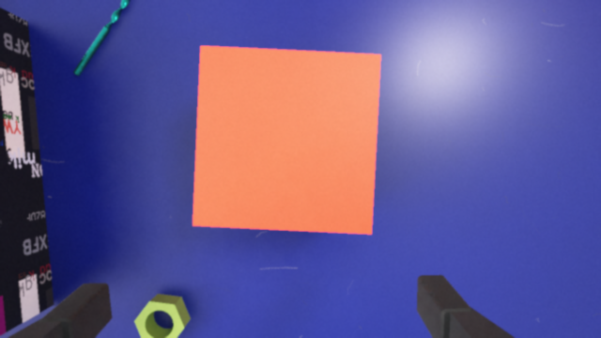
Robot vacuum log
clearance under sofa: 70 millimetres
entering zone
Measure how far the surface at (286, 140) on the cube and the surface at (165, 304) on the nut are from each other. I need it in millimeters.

100 millimetres

